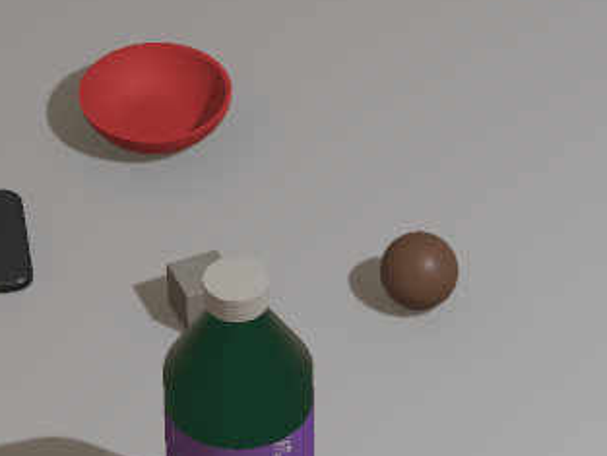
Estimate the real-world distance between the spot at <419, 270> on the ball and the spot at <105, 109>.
About 0.2 m, straight-line.
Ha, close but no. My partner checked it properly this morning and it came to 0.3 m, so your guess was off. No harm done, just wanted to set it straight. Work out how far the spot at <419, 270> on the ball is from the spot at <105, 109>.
You said it's 0.3 m.
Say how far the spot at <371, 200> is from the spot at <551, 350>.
I get 0.2 m.
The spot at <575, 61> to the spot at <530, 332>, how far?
Straight line: 0.3 m.
